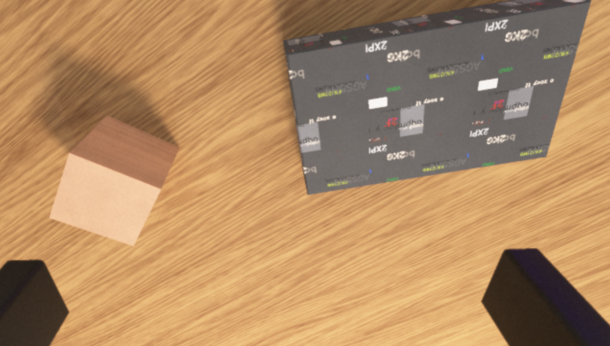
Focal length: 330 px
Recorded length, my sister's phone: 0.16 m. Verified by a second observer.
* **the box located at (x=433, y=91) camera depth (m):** 0.17
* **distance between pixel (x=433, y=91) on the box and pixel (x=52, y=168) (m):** 0.24
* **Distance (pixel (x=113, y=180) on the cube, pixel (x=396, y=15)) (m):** 0.17
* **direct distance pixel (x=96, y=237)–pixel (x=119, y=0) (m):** 0.17
